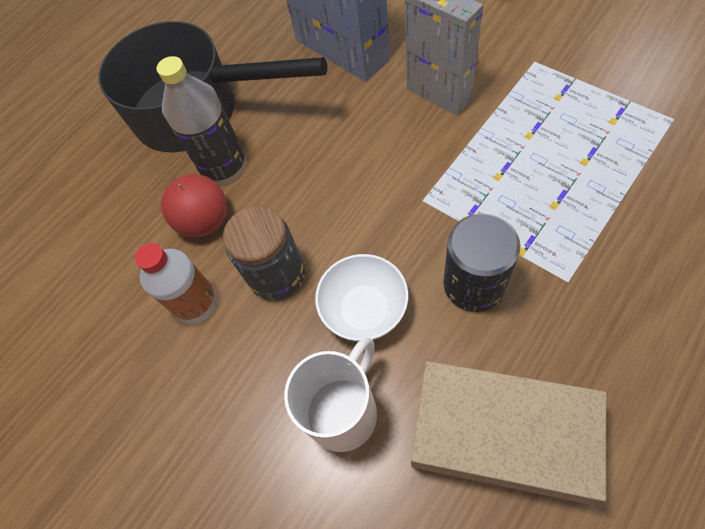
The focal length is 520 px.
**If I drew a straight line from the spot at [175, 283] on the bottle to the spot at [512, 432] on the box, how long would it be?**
It comes to 38.3 centimetres.

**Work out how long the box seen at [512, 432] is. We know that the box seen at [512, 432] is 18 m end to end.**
I think there's been a mix-up: it looks like 17.5 centimetres, not 18 m.

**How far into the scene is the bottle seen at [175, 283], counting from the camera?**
57.7 centimetres.

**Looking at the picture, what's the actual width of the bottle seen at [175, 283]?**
Something like 5.5 centimetres.

